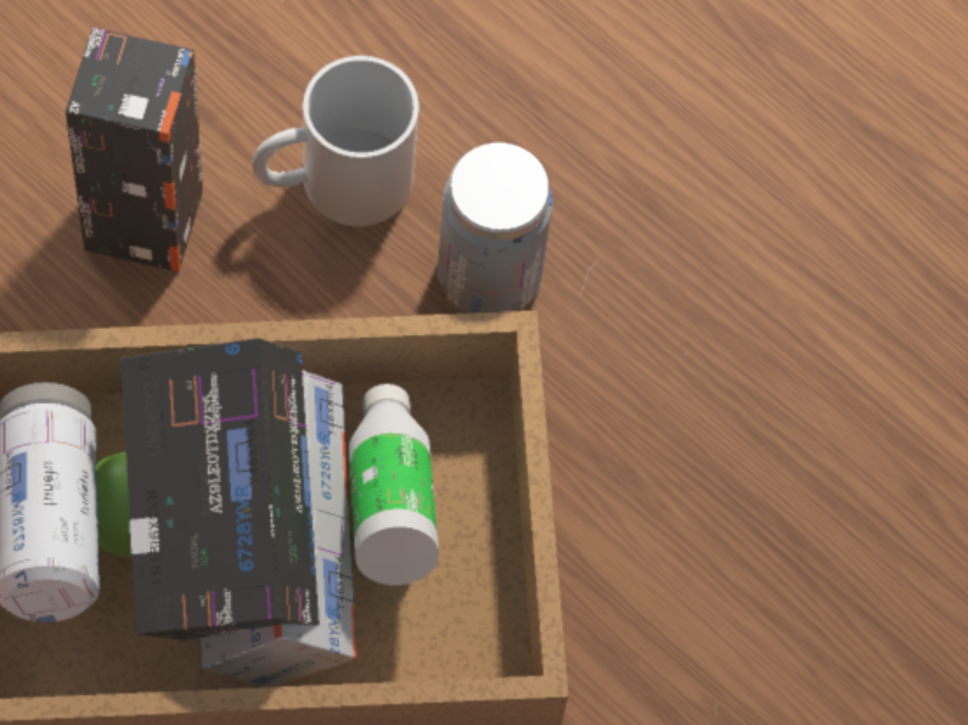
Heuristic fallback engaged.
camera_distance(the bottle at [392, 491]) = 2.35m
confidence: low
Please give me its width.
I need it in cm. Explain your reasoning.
Depth ≈ 202.4 cm
Edge pixels: (352, 487), (432, 481)
Apparent size = √((432 - 352)² + (487 - 481)²) = 80 px
Focal length ≈ 3260 px
Real size = depth × apparent size / focal length = 202.4 × 80 / 3260 = 5.0 cm
